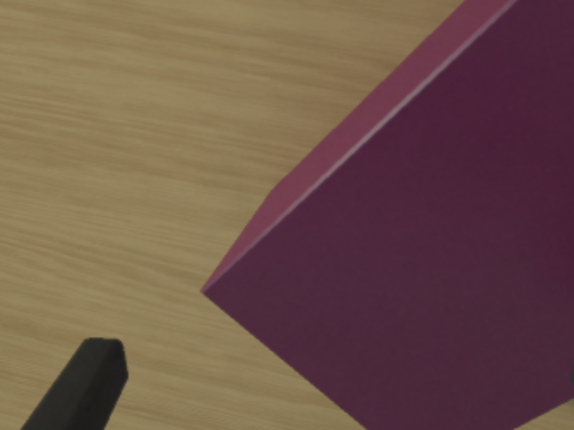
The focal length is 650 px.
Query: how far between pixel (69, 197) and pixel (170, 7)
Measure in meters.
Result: Around 0.085 m
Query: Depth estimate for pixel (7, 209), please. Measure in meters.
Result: Around 0.252 m
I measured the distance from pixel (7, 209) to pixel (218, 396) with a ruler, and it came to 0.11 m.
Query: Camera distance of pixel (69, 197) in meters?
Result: Around 0.244 m
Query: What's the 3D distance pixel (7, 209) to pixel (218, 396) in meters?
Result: 0.11 m
